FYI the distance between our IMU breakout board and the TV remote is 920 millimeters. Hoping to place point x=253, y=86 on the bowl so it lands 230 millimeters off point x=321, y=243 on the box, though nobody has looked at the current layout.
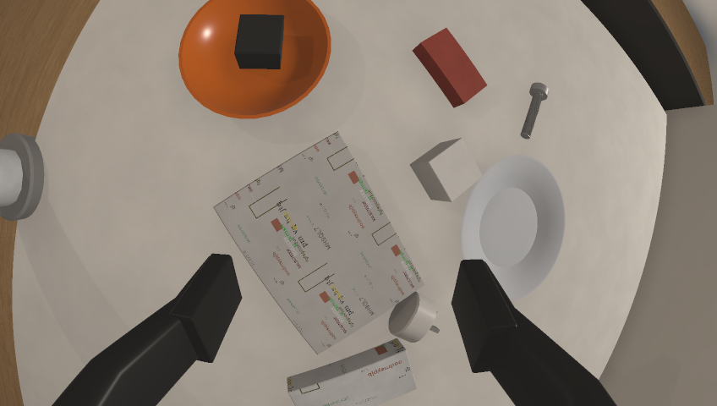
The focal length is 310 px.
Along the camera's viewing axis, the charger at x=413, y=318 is 250 millimeters out.
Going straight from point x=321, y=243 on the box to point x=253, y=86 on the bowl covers 144 millimeters.
